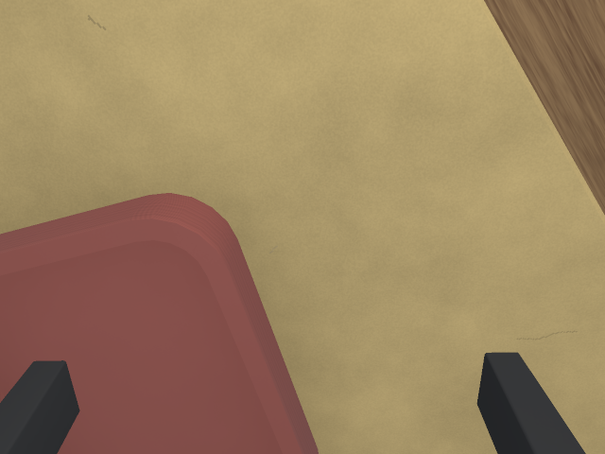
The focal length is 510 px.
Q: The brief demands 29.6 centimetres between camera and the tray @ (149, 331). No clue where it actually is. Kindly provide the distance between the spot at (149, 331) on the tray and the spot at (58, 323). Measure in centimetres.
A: 3.9 centimetres
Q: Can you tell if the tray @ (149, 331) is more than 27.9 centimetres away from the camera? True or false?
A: false
